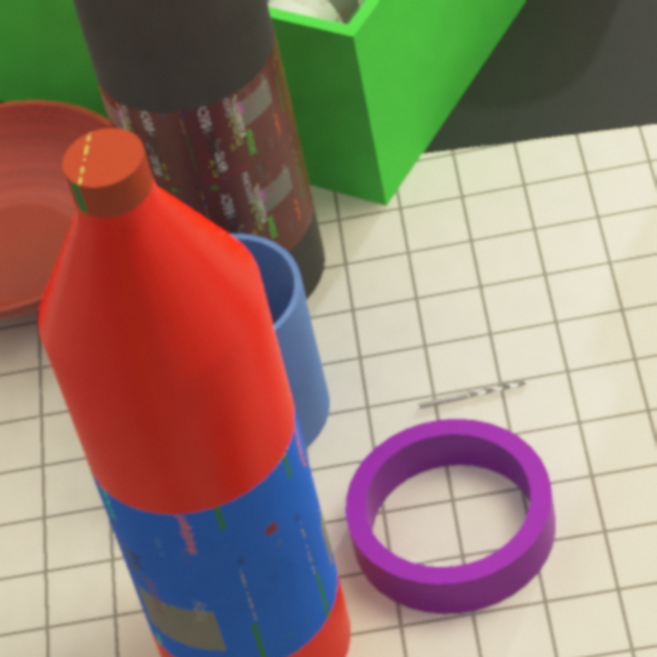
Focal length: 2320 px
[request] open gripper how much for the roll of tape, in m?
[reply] Somewhere near 0.093 m.
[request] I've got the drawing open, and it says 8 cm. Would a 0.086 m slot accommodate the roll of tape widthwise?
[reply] Yes
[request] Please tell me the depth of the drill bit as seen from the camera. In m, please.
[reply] Depth: 0.97 m.
